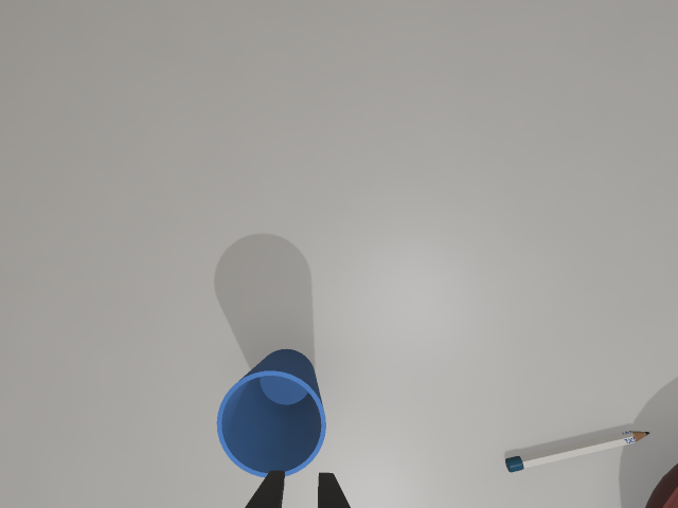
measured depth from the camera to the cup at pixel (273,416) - 0.397 metres
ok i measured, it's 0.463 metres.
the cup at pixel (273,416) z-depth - 0.463 metres
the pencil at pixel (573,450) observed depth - 0.487 metres
